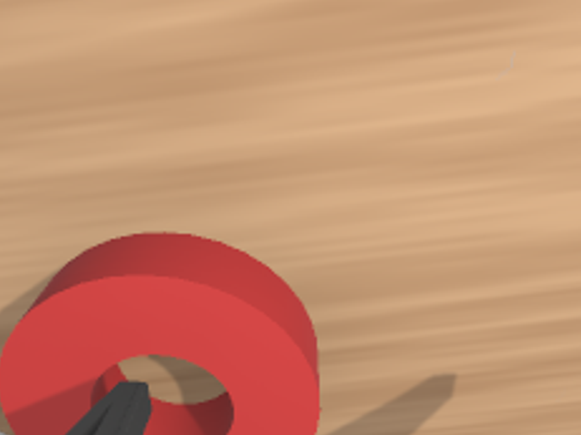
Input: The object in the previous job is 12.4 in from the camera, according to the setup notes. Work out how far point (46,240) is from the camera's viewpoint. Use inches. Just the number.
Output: 5
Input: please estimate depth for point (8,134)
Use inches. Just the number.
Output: 4.6
